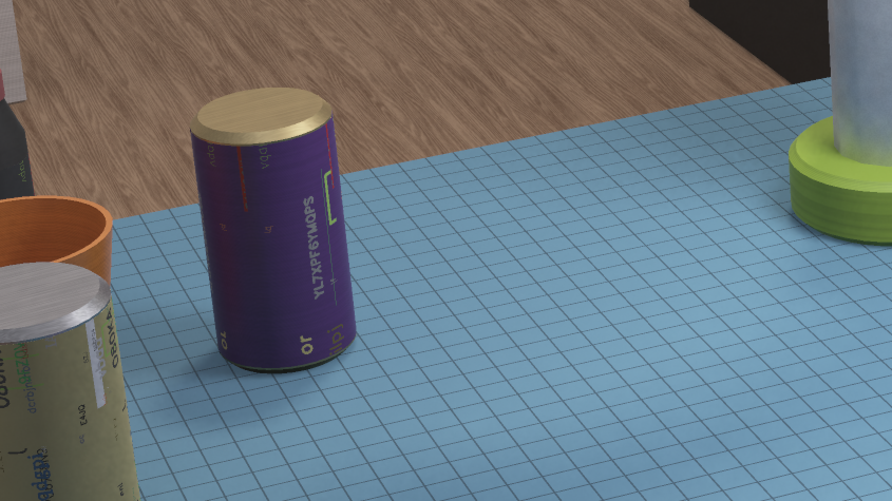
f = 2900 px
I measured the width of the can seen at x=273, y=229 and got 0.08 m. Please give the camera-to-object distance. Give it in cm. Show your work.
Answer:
Actual span = 8.0 cm, as given
Edges: (204, 238), (344, 222)
Span in the image = √((344 − 204)² + (238 − 222)²) = 141 px
Depth = focal length × actual span / span in the image = 2900 × 8.0 / 141 = 164.5 cm
